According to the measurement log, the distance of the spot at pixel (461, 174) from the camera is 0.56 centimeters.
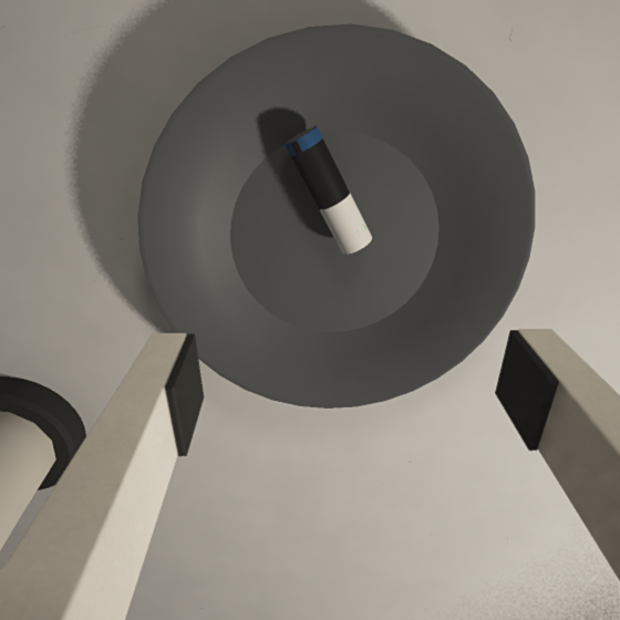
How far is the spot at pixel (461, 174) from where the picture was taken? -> Roughly 23.7 centimeters. The 0.56 centimeters figure must have the wrong number or unit.
